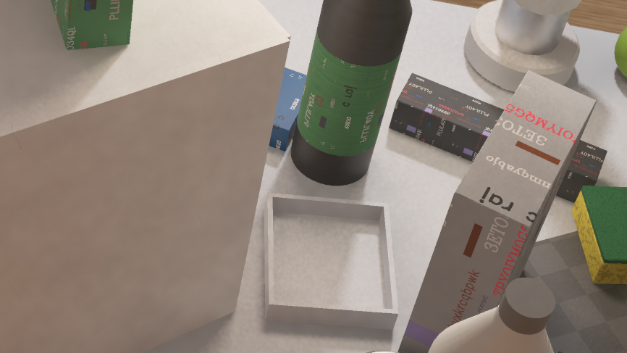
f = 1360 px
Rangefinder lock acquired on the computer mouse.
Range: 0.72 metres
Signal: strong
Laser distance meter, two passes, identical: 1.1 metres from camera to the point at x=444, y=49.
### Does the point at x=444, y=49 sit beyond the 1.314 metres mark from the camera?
nope

